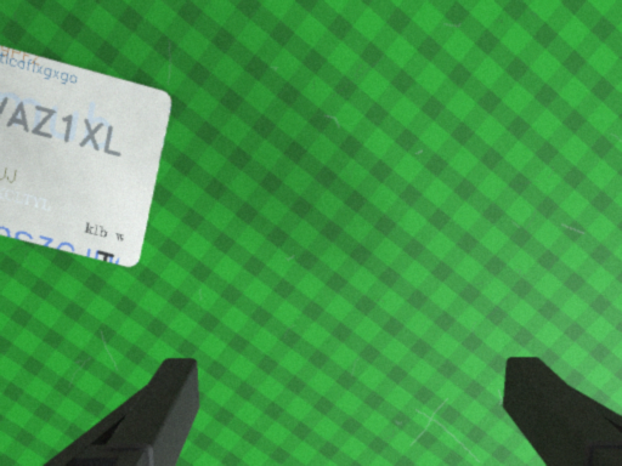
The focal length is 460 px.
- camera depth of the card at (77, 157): 0.135 m.
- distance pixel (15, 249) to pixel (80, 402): 0.054 m.
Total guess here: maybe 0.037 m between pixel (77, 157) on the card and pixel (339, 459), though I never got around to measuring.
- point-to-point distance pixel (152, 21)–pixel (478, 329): 0.135 m.
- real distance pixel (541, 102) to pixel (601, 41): 0.023 m.
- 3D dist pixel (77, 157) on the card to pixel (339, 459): 0.128 m.
